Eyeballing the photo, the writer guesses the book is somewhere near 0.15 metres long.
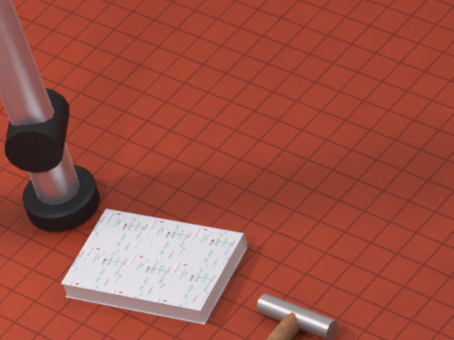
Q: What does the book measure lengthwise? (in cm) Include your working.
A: Distance from the camera ≈ 375.4 cm
Endpoints: (80, 250), (229, 280)
Size in pixels = √((229 - 80)² + (280 - 250)²) = 152 px
Focal length ≈ 2820 px
Real size = distance from the camera · size in pixels / focal length = 375.4 · 152 / 2820 = 20.2 cm
